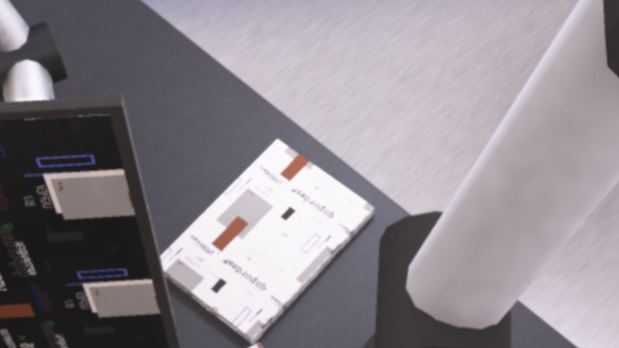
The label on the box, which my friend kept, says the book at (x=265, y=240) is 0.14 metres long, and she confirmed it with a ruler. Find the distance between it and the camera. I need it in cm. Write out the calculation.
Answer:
True span ≈ 14.0 cm (your figure)
Opposite edges: (202, 305), (324, 172)
Span in the image = sqrt((324 - 202)^2 + (305 - 172)^2) = 180 px
Focal length ≈ 1320 px
Distance = focal length * true span / span in the image = 1320 * 14.0 / 180 = 102.7 cm
